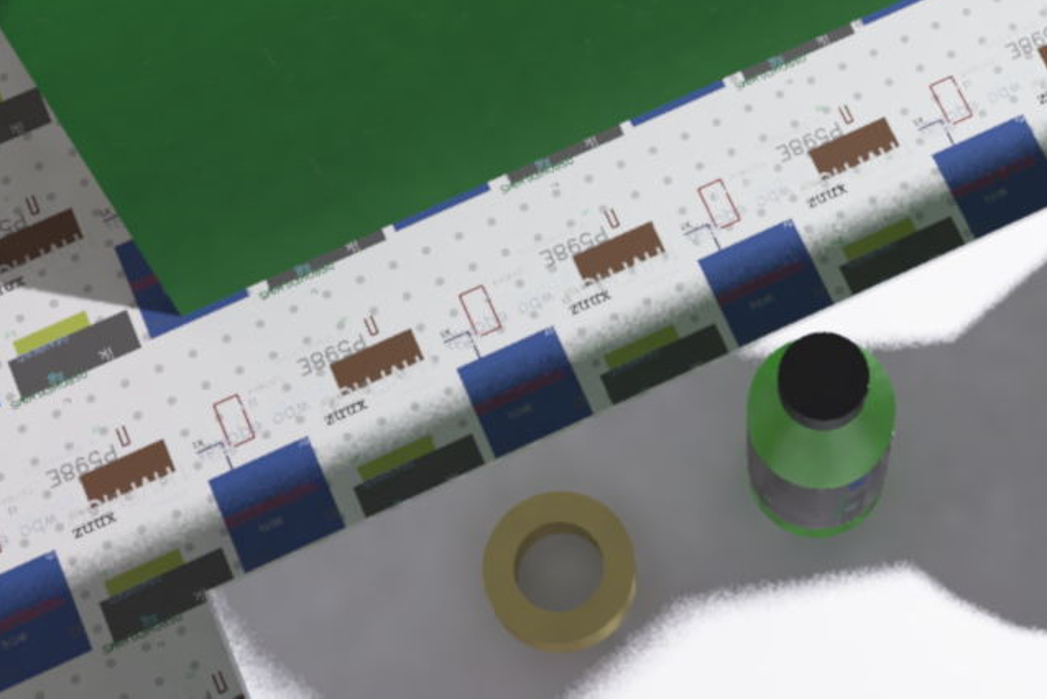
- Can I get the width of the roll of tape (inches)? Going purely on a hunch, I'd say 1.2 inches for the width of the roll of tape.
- 2.1 inches
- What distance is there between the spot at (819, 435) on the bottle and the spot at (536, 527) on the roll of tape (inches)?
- 5.3 inches
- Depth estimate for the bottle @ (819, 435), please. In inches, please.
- 38.1 inches
